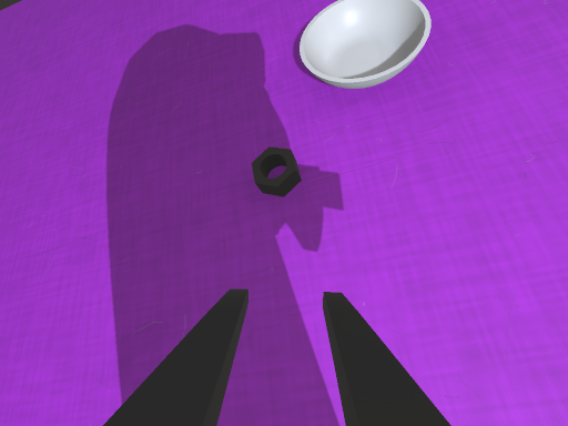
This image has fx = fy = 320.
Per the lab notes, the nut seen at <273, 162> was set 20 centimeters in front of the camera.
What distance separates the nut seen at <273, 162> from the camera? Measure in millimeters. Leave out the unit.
200
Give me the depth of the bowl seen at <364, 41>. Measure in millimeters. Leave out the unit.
221
